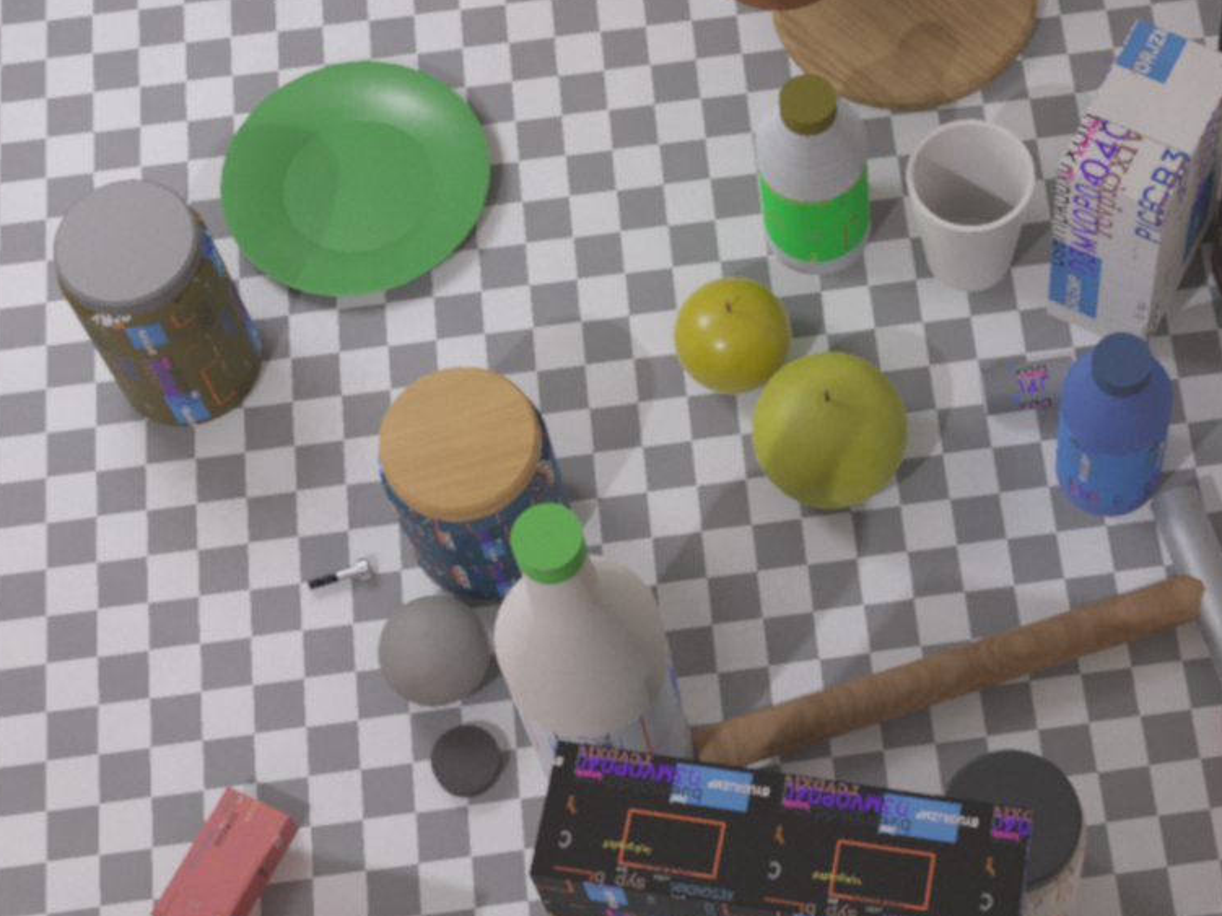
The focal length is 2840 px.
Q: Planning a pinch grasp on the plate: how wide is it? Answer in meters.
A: 0.15 m
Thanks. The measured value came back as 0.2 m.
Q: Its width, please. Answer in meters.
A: 0.2 m
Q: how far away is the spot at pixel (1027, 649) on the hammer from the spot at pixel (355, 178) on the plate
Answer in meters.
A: 0.63 m
